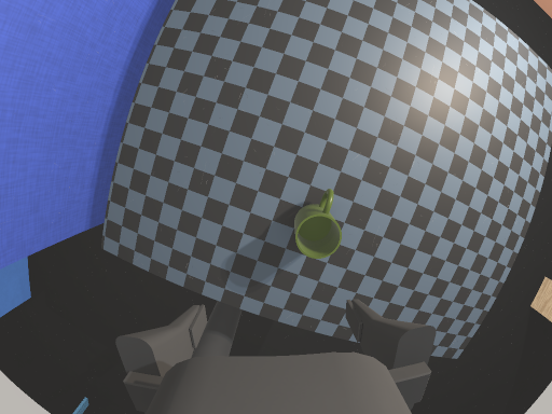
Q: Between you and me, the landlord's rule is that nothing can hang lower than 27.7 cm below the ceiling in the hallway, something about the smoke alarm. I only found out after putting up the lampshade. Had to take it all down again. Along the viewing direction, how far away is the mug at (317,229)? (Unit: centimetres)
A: Approx. 48.1 cm.
